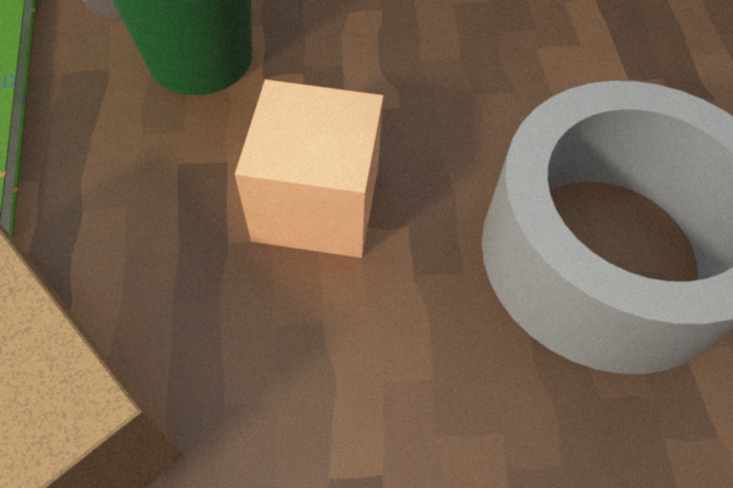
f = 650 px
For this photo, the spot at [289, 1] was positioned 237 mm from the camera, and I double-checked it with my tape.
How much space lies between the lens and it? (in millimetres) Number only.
237
